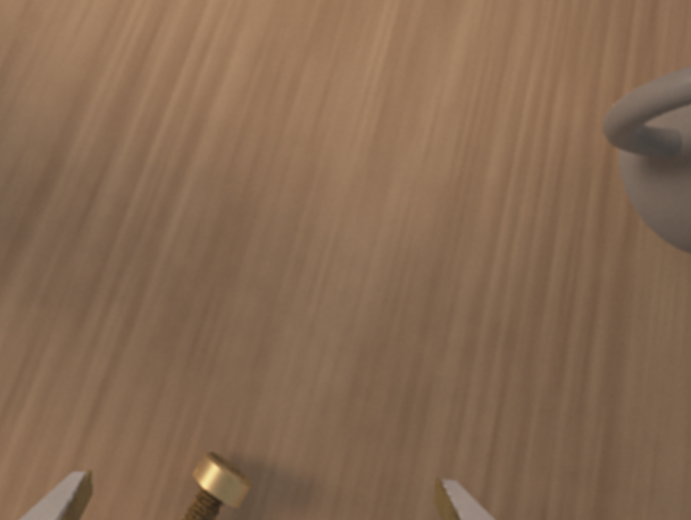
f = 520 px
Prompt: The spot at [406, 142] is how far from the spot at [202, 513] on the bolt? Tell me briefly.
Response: About 13.1 centimetres, straight-line.

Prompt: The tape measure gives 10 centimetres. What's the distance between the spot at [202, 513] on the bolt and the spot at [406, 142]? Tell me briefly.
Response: 10 centimetres

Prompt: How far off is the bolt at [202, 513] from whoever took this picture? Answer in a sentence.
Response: The depth is 10.9 centimetres.

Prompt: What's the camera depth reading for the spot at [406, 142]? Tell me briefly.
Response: 14.2 centimetres.

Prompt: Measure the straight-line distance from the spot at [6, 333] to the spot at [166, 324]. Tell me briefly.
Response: Straight line: 3.4 centimetres.

